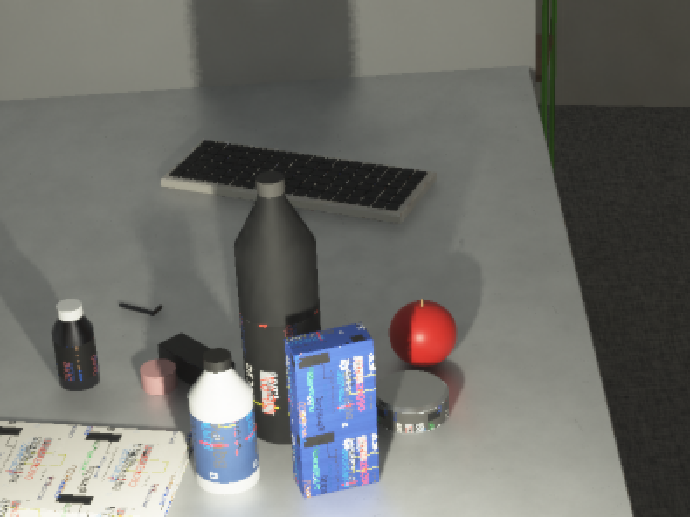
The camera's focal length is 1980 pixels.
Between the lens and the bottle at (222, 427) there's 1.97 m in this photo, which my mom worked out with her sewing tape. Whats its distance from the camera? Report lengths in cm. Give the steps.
Depth = 197.0 cm (your figure)
Answer: 197.0 cm
